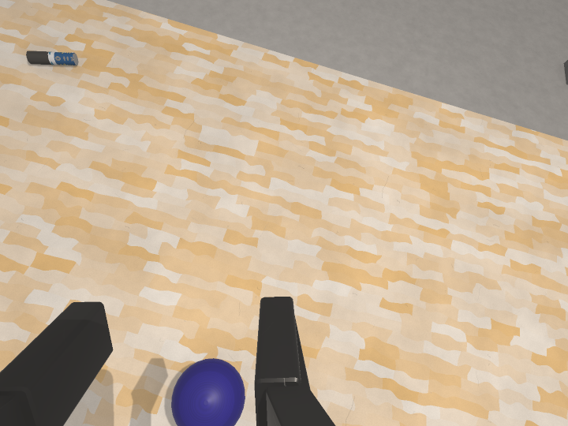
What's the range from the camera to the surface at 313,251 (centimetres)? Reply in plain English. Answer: The distance from the camera to the surface at 313,251 is 34.9 cm.
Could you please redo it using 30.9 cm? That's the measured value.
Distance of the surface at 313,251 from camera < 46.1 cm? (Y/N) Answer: Y
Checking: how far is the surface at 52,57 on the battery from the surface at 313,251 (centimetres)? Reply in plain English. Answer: A string stretched from the surface at 52,57 on the battery to the surface at 313,251 would measure 33.2 cm.
